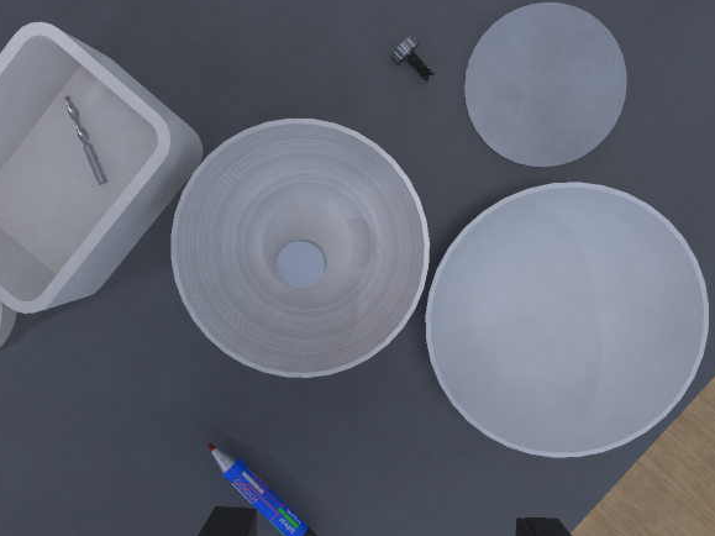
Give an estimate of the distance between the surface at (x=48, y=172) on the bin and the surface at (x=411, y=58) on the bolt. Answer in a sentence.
As the crow flies, the surface at (x=48, y=172) on the bin to the surface at (x=411, y=58) on the bolt is 10.1 inches.
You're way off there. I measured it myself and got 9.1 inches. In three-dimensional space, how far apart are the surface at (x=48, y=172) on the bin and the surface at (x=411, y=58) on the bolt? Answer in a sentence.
The distance from the surface at (x=48, y=172) on the bin to the surface at (x=411, y=58) on the bolt is 9.1 inches.
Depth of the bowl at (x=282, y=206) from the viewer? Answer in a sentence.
Relative to the camera, the bowl at (x=282, y=206) sits at a depth of 14.4 inches.
